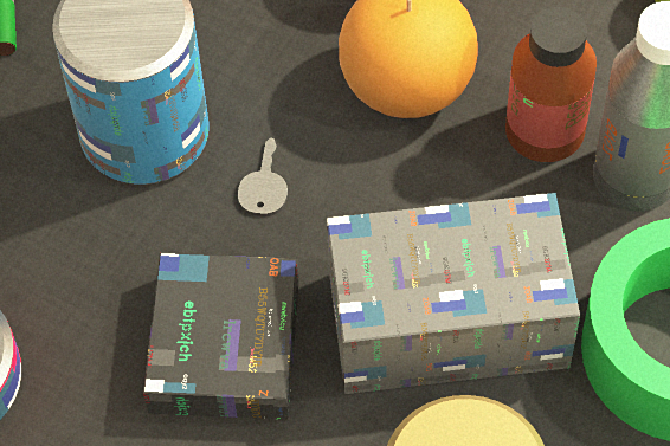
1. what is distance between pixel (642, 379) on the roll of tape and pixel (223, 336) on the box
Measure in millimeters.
About 219 mm.
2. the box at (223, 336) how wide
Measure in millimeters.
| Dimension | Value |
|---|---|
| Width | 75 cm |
About 75 mm, going by the photo. Is 75 cm a typo?
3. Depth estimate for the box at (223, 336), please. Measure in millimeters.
That's 1006 mm.
